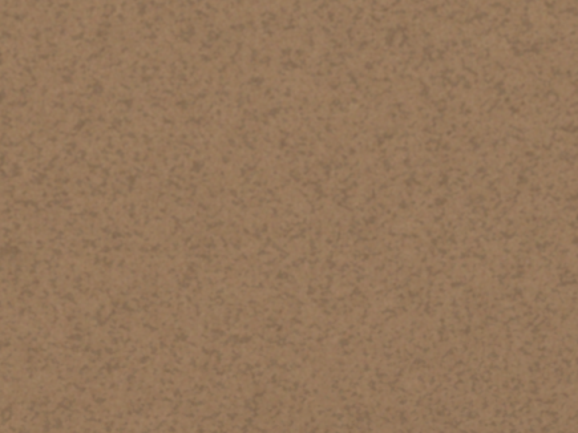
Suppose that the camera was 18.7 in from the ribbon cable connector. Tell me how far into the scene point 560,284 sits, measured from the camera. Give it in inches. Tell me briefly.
Roughly 18 in.
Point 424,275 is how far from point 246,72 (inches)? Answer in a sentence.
It's about 2.1 in.
